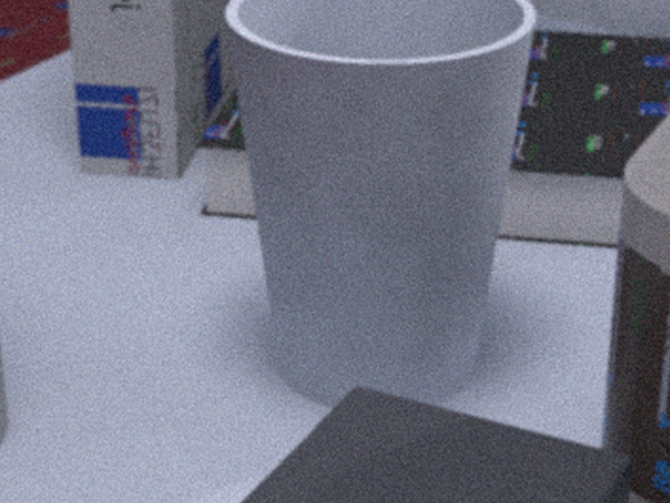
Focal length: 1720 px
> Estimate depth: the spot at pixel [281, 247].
46 centimetres.
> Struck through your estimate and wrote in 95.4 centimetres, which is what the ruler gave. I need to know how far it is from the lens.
95.4 centimetres.
